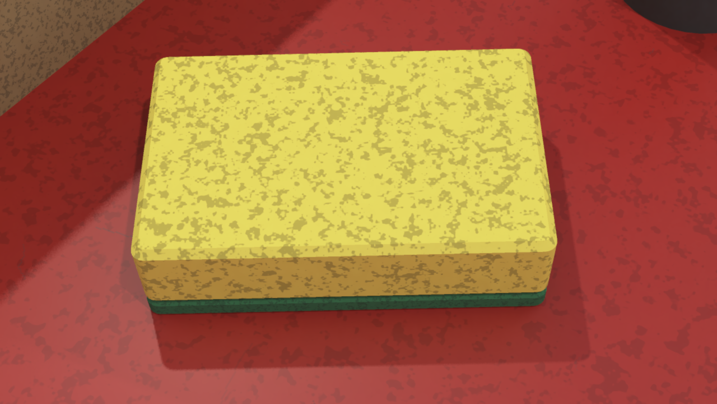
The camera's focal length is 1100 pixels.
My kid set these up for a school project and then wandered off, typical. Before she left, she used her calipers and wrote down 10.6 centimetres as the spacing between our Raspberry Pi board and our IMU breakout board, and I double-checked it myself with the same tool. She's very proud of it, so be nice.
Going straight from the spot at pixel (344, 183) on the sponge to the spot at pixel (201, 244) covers 4 centimetres.
